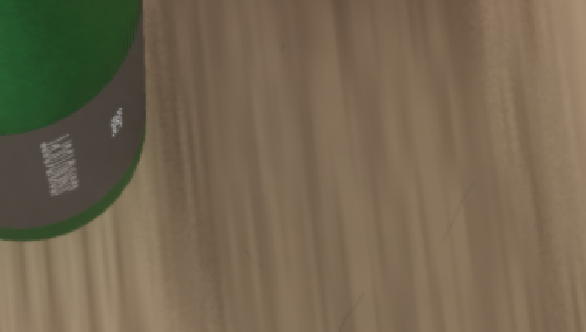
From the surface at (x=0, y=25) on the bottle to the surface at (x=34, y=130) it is 3.9 centimeters.
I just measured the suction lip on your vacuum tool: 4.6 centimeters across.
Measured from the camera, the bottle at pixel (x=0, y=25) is 40.7 centimeters away.
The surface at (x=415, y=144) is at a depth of 54.5 centimeters.
